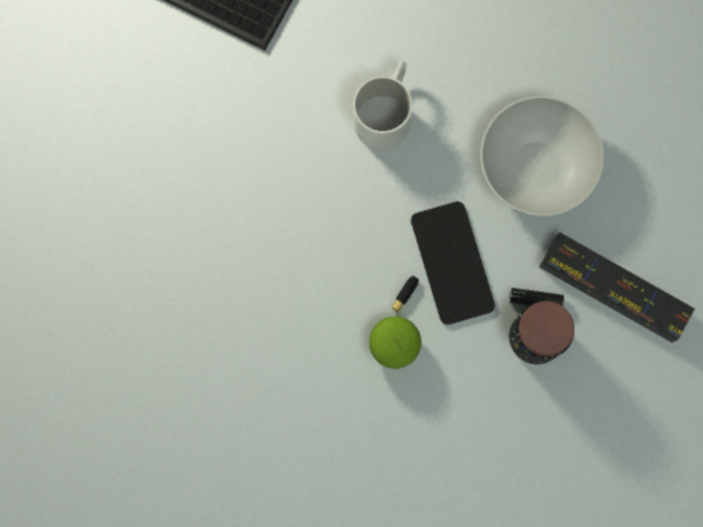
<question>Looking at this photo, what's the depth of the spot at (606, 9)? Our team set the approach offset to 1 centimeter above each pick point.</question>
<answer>~175 centimeters</answer>
